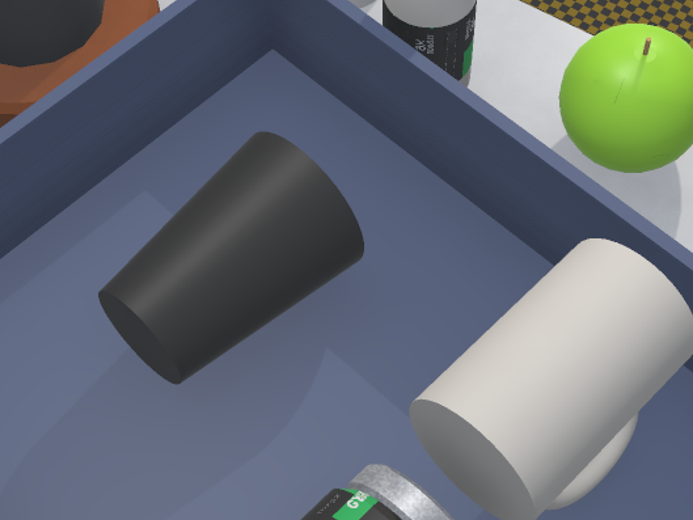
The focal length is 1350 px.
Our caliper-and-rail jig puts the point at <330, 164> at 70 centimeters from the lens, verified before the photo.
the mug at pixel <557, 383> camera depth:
52.2 centimeters
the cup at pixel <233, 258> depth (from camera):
59.2 centimeters
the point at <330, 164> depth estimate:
70 centimeters
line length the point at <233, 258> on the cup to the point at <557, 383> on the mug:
15.6 centimeters
